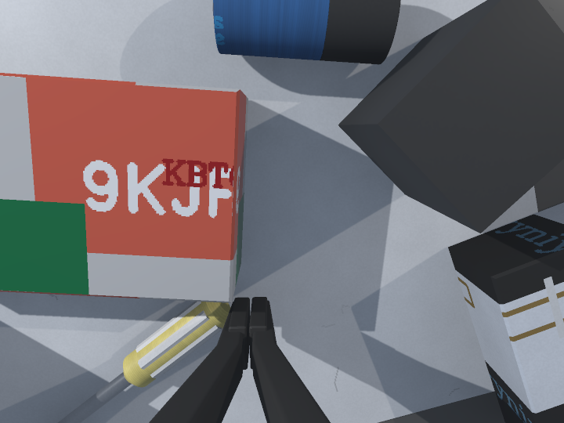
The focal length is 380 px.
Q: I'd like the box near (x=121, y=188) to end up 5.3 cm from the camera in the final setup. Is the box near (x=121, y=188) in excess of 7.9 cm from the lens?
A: yes
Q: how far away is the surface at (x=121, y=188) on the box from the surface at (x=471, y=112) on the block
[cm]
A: As the crow flies, the surface at (x=471, y=112) on the block to the surface at (x=121, y=188) on the box is 8.7 cm.
